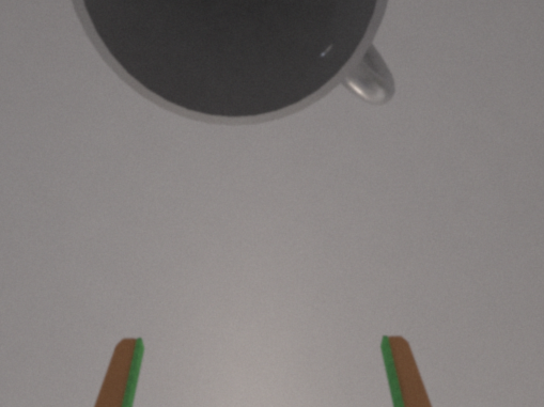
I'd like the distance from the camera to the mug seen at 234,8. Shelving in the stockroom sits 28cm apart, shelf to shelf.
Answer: About 23cm.
